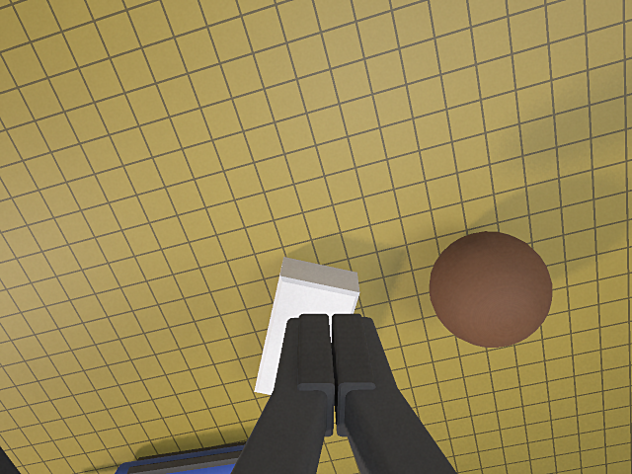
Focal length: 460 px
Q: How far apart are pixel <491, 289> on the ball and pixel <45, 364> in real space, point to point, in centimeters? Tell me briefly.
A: About 18.8 centimeters.
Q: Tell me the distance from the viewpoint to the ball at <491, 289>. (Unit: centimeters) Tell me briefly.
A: The camera is 14.1 centimeters from the ball at <491, 289>.
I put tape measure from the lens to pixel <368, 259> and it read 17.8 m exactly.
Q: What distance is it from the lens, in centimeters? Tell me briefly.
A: That 17.8 m doesn't fit this picture. I'd estimate 17.8 centimeters.
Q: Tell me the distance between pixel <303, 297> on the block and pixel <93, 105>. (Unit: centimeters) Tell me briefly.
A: I'd say 9.8 centimeters.
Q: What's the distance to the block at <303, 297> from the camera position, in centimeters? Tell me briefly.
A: It's about 16.5 centimeters away.
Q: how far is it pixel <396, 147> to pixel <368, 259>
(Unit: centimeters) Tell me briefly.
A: ~4.4 centimeters
